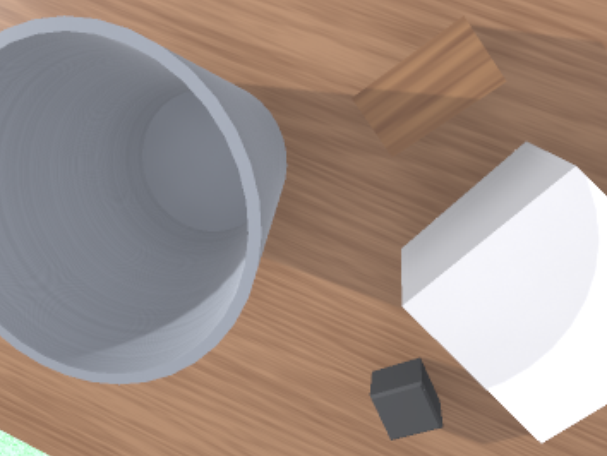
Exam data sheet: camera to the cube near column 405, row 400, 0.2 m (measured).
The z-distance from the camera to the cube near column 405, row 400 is 0.2 m.
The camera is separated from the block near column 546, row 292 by 0.15 m.
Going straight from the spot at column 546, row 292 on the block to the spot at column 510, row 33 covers 0.09 m.
